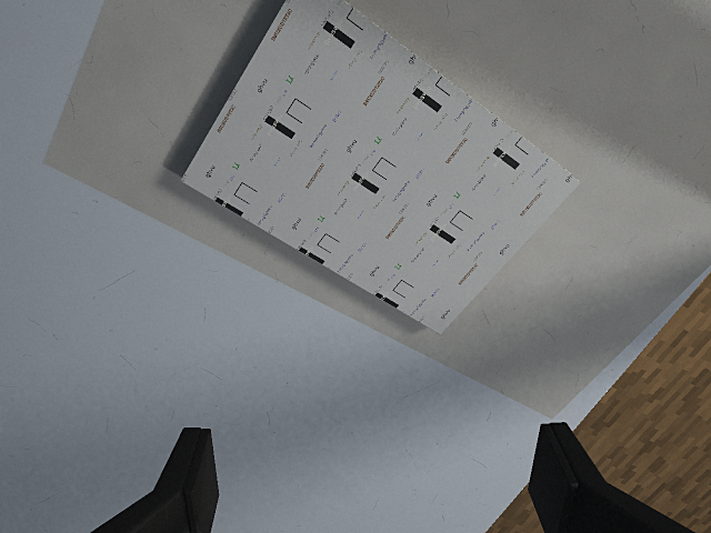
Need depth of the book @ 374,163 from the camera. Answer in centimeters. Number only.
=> 35.8
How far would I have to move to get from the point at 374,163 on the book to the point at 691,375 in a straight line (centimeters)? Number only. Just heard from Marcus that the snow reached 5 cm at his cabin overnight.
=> 141.1
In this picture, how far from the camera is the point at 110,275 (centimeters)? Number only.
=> 40.8
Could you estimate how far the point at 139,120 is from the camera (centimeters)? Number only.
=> 35.6
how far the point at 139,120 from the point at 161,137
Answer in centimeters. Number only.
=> 1.6
